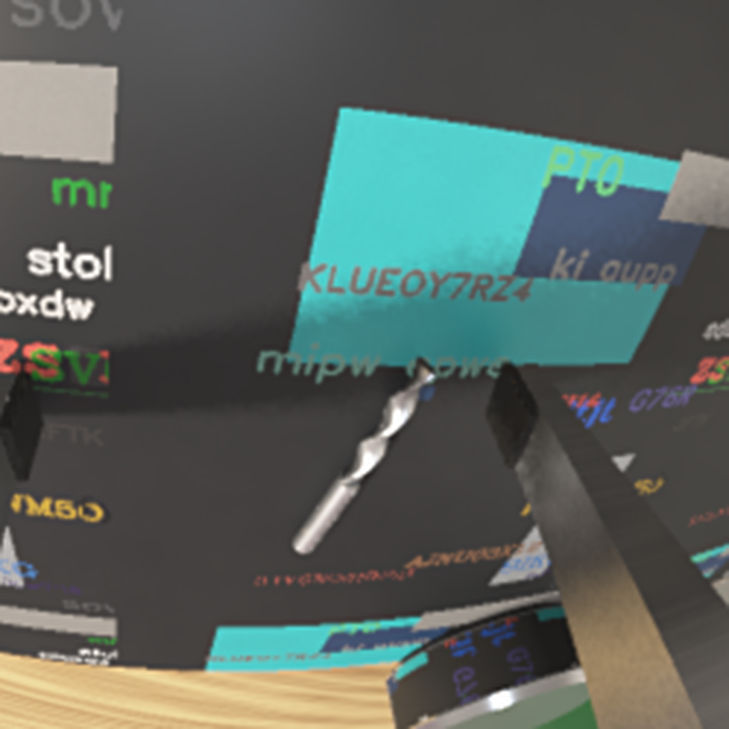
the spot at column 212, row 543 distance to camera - 14.3 cm.
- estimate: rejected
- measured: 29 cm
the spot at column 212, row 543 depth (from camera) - 29 cm.
